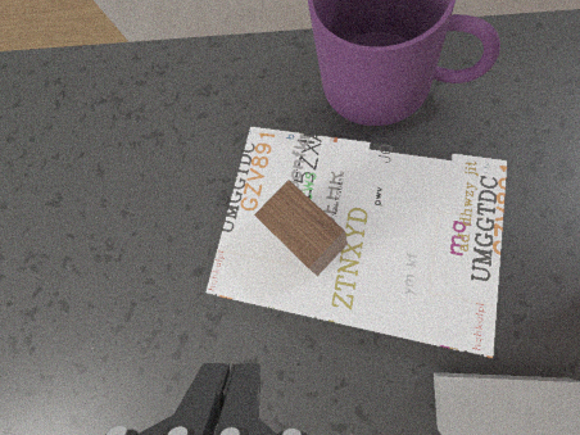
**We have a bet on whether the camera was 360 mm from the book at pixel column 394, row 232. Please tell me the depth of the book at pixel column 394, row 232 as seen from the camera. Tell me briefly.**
The depth of the book at pixel column 394, row 232 is 274 mm.

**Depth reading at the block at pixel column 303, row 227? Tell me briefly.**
The z-distance from the camera to the block at pixel column 303, row 227 is 237 mm.

